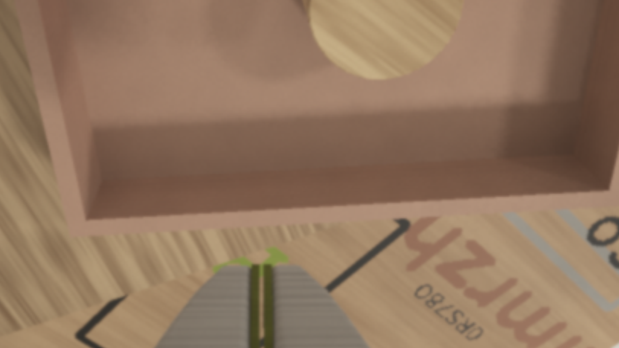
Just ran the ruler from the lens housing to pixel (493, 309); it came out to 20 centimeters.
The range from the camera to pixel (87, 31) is 14 centimeters.
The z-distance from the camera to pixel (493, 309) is 20 centimeters.
